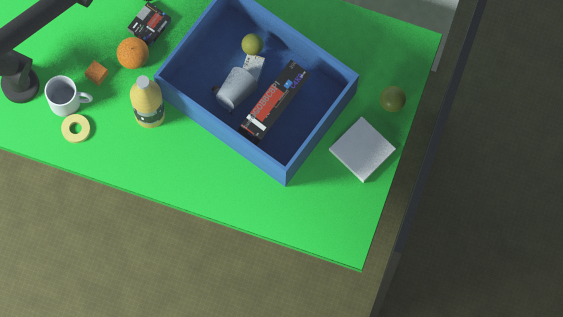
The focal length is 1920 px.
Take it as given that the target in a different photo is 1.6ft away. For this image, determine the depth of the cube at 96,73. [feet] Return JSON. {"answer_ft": 15.7}
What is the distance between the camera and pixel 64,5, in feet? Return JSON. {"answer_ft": 14.7}
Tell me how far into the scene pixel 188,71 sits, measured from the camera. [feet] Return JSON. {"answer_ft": 15.9}
